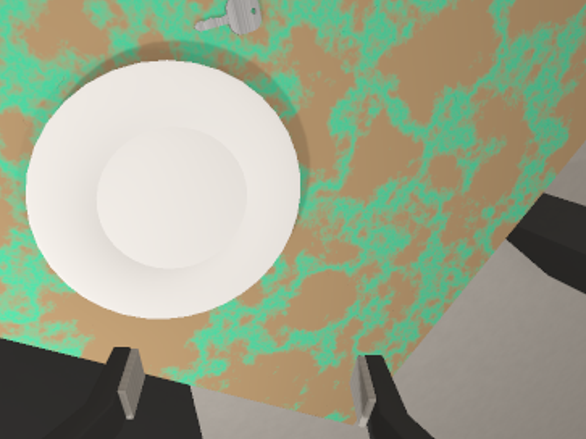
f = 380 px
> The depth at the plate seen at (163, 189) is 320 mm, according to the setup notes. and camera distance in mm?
320 mm
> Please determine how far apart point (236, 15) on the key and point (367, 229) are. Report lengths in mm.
About 258 mm
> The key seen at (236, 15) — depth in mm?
About 297 mm
